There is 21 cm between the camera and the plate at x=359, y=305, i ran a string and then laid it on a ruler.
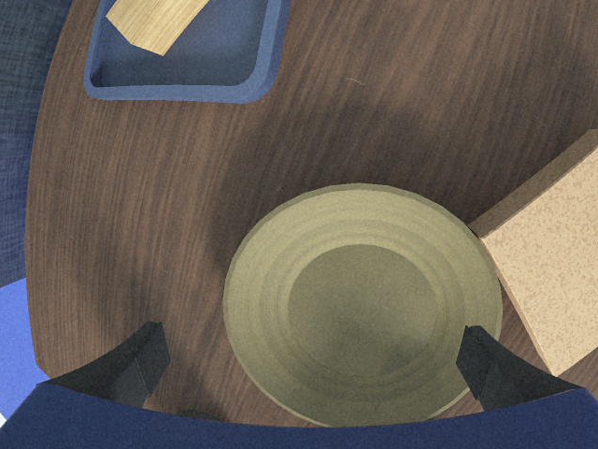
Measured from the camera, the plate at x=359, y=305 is 21 cm away.
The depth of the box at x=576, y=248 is 13.9 cm.
